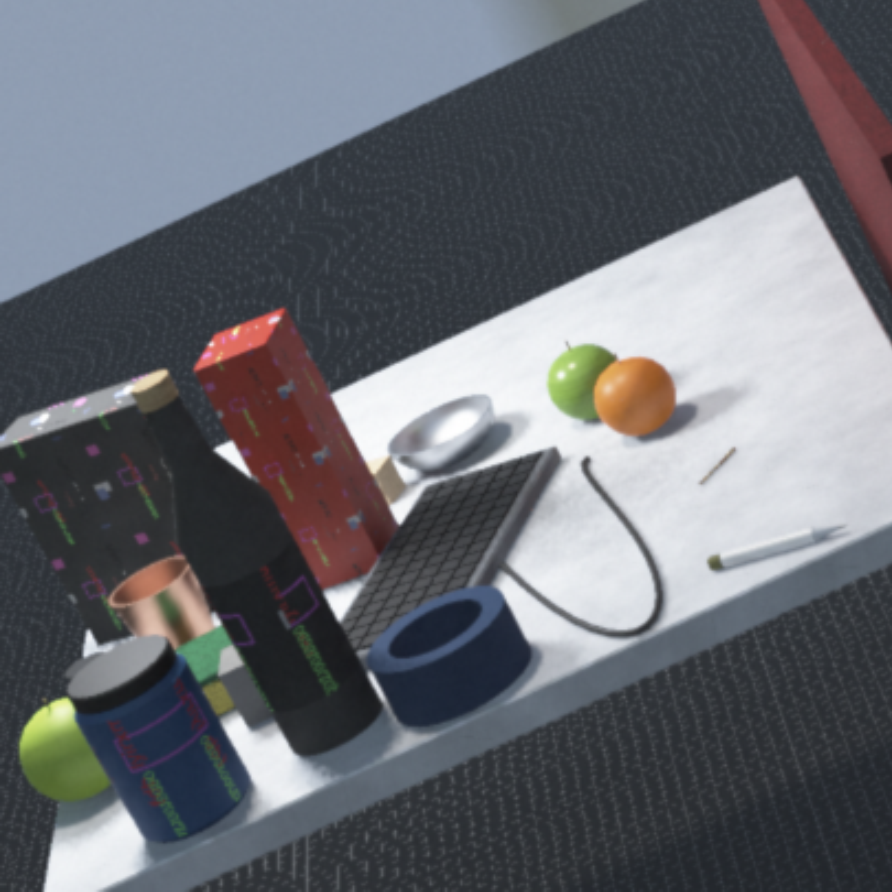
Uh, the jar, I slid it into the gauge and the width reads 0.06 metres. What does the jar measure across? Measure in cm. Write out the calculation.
True span = 6.0 cm (from the question)
Answer: 6.0 cm
